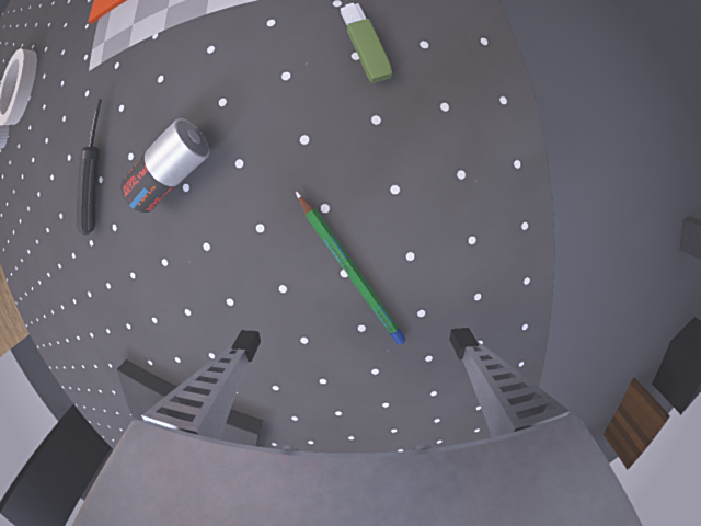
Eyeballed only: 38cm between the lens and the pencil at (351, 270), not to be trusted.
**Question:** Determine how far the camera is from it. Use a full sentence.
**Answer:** Seen from the camera, the pencil at (351, 270) lies at a depth of 17.5cm.

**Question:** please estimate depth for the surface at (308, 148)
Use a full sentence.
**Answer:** Along the camera's viewing axis, the surface at (308, 148) is 15.6cm out.

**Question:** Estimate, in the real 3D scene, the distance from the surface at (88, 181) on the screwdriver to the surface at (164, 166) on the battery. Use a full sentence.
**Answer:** A string stretched from the surface at (88, 181) on the screwdriver to the surface at (164, 166) on the battery would measure 10.9cm.

